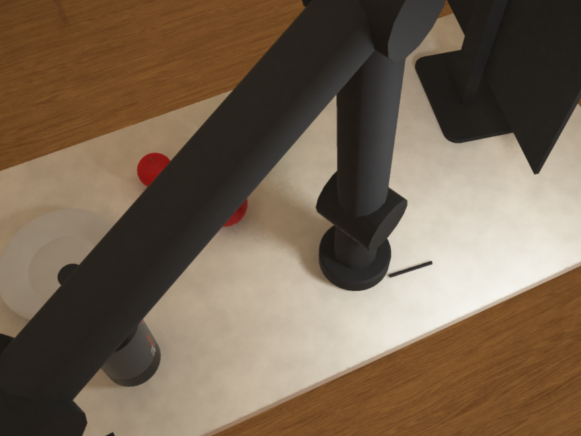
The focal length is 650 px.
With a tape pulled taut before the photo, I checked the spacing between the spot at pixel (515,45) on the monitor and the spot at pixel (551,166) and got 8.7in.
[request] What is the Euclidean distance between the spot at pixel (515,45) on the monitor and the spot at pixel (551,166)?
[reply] 8.7in.
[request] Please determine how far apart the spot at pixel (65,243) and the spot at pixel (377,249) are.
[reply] 17.8in.
